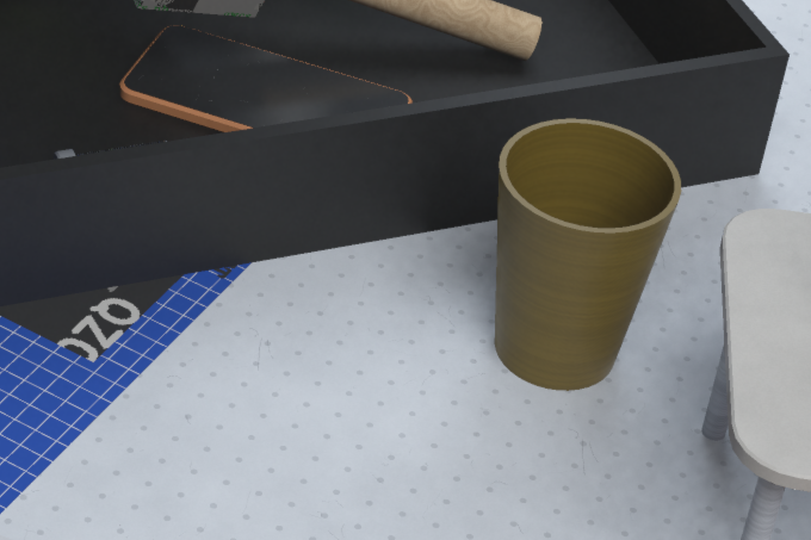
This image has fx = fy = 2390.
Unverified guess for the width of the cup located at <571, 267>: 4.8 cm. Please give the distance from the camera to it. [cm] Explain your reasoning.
Actual size ≈ 6.8 cm
Edge pixels: (497, 253), (656, 257)
Apparent size = √((656 − 497)² + (257 − 253)²) = 159 px
Distance from the camera = focal length × actual size / apparent size = 2390 × 6.8 / 159 = 102.2 cm
